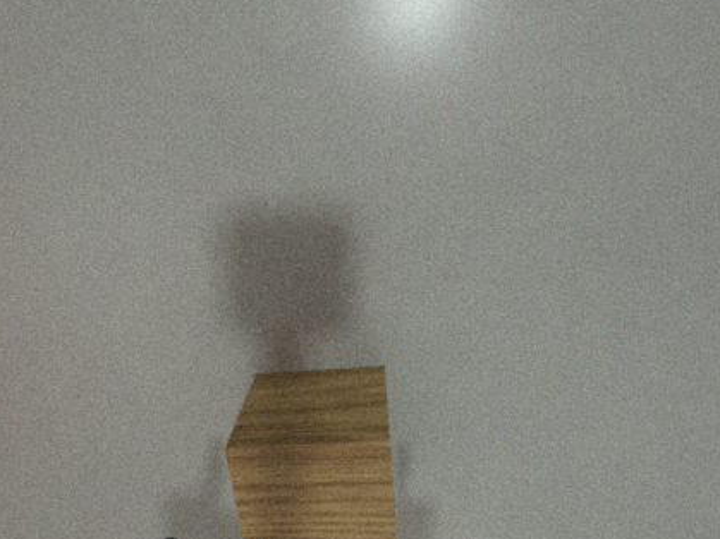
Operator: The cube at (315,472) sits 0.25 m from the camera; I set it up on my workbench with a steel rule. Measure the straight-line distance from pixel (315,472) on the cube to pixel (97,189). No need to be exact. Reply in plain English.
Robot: Going straight from pixel (315,472) on the cube to pixel (97,189) covers 0.19 m.
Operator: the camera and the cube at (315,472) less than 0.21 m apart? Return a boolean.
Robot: False
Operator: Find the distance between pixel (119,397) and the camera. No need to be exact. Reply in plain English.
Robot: Pixel (119,397) is at a depth of 0.33 m.
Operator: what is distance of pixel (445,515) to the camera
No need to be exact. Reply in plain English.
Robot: Pixel (445,515) sits 0.35 m from the camera.
